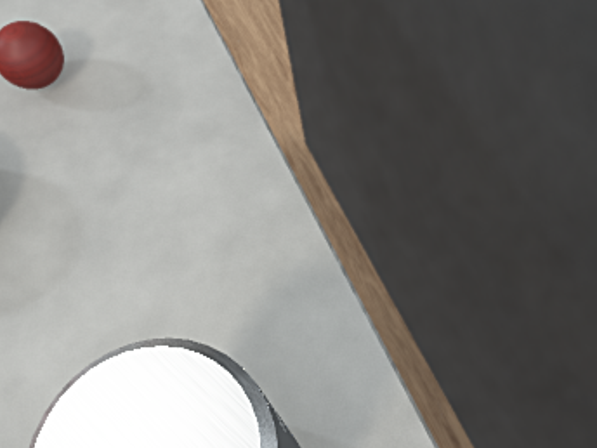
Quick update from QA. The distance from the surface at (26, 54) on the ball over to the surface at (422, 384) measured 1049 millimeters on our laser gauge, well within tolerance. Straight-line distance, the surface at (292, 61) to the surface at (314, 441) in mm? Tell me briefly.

Straight line: 1103 millimeters.

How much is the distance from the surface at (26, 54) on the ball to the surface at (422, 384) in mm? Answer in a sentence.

It comes to 1049 millimeters.

